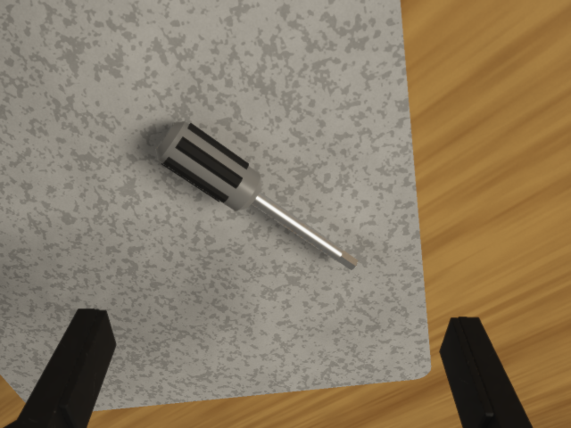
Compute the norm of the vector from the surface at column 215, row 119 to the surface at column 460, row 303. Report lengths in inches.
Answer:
Approx. 6.2 inches
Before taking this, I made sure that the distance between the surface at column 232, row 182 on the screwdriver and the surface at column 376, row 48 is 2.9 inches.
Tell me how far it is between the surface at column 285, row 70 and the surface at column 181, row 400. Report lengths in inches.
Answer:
Approx. 8.8 inches
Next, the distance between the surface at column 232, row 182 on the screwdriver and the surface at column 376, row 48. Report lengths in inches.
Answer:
2.9 inches
